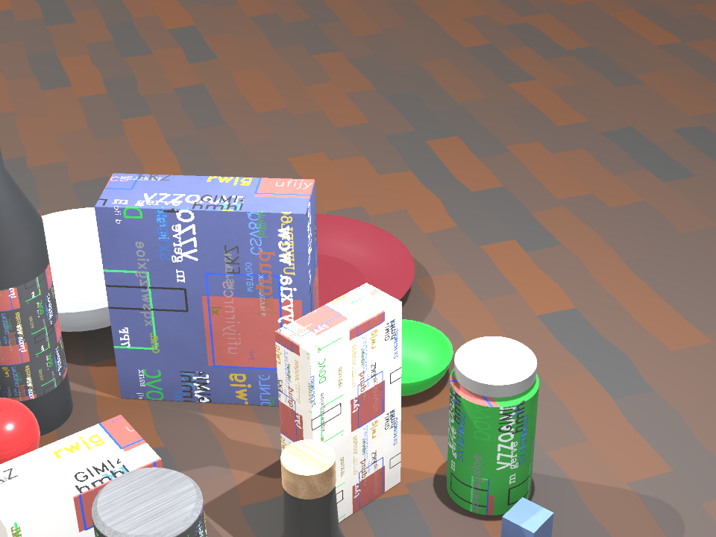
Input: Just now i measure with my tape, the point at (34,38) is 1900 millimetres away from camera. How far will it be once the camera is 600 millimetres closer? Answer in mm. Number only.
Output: 1300
